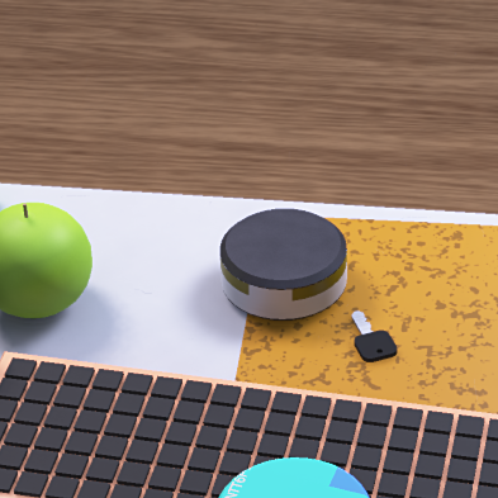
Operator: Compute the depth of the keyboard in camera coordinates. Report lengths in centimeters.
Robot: About 107.5 centimetres.
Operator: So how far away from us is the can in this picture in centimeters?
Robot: Around 116.7 centimetres.
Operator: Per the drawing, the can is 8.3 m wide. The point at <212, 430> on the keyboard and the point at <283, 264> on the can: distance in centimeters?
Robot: About 14.4 centimetres.
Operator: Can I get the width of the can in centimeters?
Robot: I think there's been a mix-up: it looks like 8.3 centimetres, not 8.3 m.
